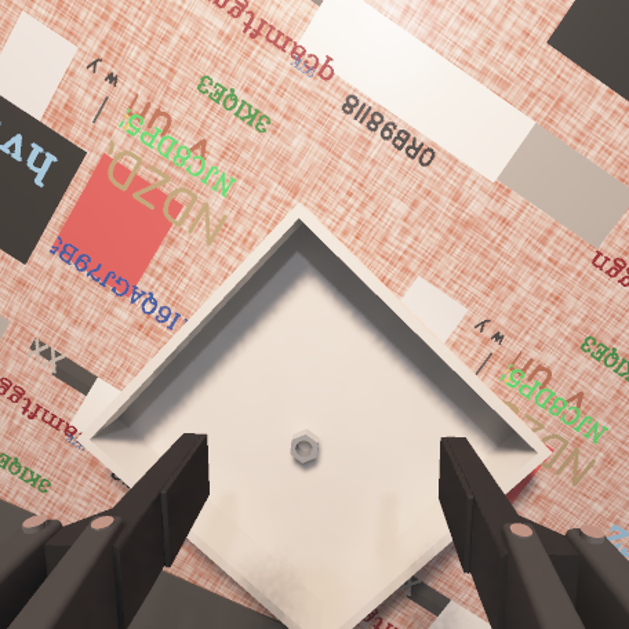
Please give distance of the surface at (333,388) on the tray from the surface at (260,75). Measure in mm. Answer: ~185 millimetres
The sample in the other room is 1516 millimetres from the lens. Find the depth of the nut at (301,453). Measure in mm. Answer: ~285 millimetres
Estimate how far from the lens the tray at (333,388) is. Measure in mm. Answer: ~281 millimetres
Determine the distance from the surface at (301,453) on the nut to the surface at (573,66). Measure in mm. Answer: ~269 millimetres
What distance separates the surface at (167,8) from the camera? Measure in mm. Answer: ~255 millimetres
